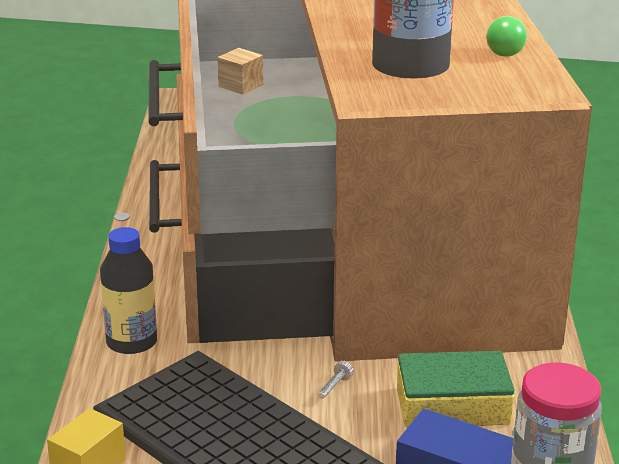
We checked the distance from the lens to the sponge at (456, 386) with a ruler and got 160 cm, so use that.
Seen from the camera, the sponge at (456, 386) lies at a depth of 160 cm.
